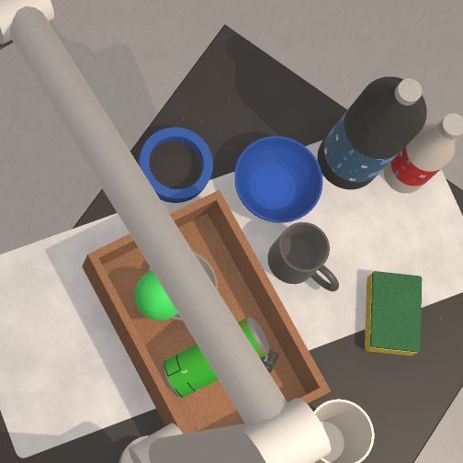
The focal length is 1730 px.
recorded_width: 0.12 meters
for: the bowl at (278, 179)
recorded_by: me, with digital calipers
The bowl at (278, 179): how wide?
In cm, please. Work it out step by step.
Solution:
Physical span = 12.0 cm (given)
So the width is 12.0 cm.
